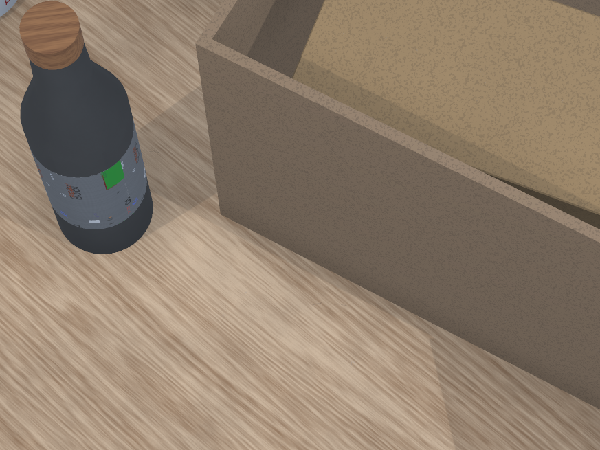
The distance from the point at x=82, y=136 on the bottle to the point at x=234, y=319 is 178 mm.
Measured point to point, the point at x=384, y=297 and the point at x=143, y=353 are 149 mm apart.
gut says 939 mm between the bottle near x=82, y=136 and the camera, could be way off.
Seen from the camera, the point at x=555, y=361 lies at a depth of 986 mm.
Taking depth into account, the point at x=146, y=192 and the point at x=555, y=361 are 262 mm apart.
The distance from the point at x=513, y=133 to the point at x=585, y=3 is 190 mm.
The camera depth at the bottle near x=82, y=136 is 920 mm.
